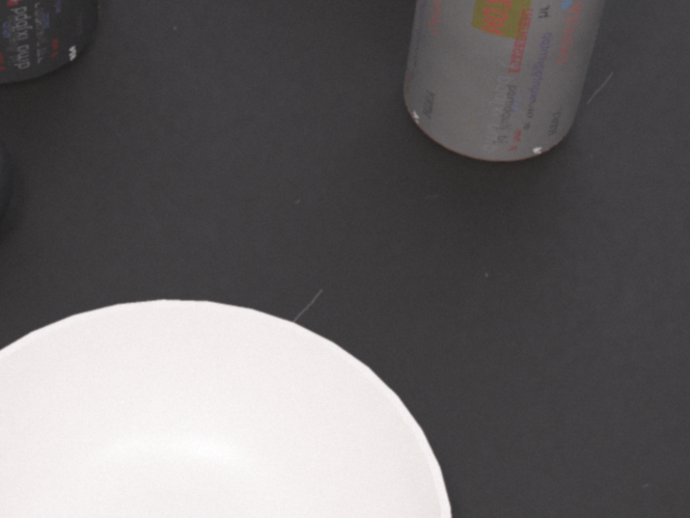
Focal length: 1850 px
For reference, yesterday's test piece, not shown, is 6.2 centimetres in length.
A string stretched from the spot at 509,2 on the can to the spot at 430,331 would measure 12.8 centimetres.
